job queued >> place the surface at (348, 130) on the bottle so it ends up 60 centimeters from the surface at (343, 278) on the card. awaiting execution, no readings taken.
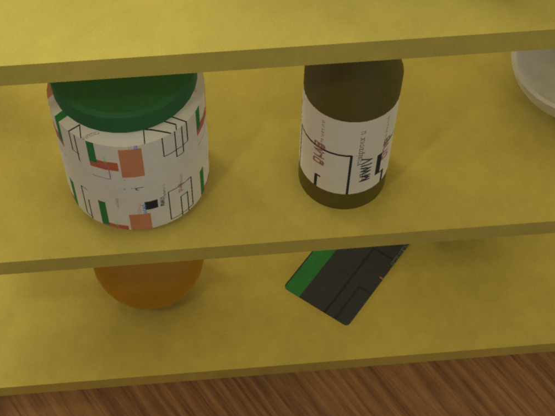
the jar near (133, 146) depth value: 51.9 centimeters.
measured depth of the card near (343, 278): 75.2 centimeters.
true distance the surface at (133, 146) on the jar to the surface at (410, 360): 29.7 centimeters.
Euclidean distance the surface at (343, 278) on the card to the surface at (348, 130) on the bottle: 23.2 centimeters.
